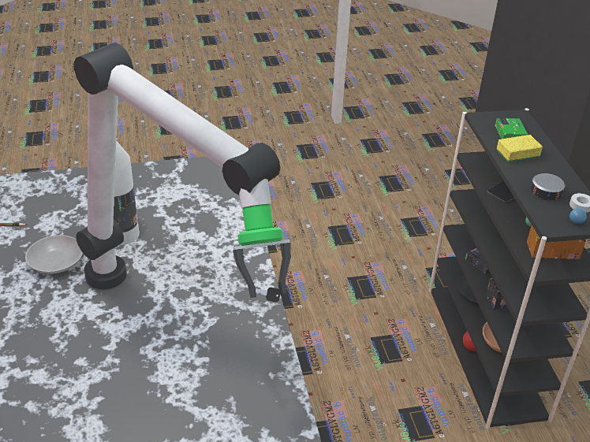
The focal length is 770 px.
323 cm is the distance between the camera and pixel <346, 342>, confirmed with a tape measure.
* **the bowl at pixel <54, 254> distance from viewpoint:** 232 cm
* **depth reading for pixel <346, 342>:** 323 cm
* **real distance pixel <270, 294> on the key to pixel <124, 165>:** 73 cm
